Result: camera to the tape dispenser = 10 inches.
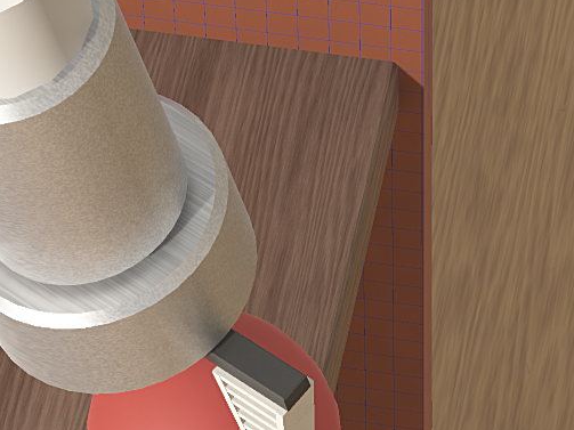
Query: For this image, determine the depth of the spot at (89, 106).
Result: It's about 42.8 inches away.
